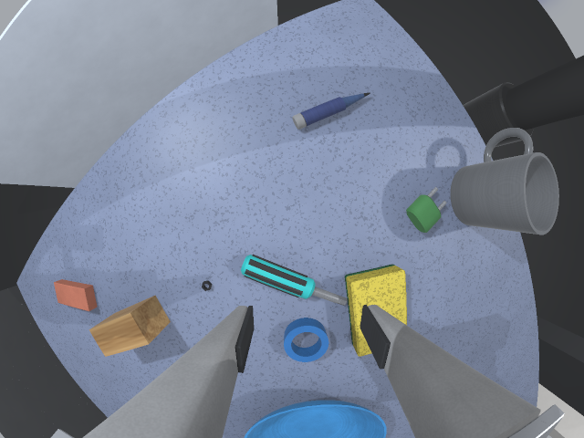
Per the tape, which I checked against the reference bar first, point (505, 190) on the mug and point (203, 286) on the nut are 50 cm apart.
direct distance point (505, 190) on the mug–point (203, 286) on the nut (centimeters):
50
